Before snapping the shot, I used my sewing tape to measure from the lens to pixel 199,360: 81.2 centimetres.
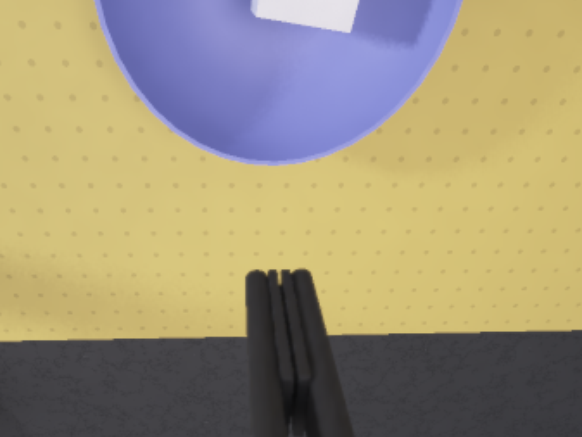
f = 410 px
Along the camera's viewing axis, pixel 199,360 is 81.2 centimetres out.
